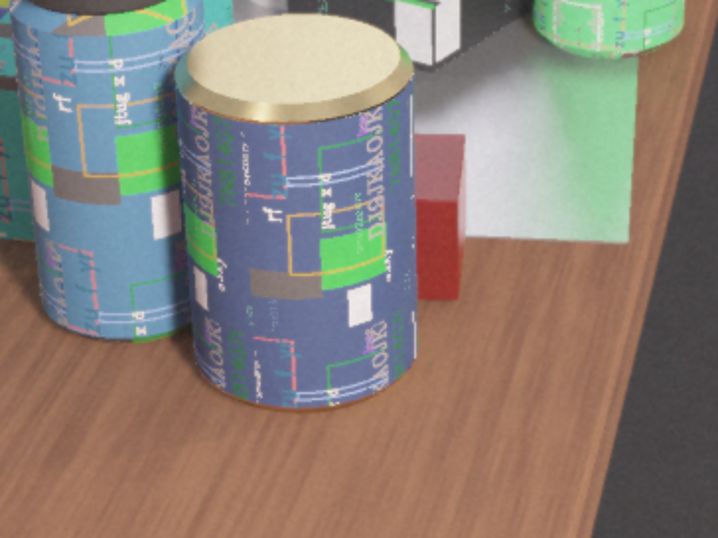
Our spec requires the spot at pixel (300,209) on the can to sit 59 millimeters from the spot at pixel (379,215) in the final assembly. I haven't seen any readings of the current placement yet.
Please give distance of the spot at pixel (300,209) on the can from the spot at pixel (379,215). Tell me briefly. That's roughly 27 millimeters.
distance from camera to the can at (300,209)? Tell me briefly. That's 670 millimeters.
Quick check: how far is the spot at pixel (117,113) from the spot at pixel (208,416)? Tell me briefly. About 101 millimeters, straight-line.
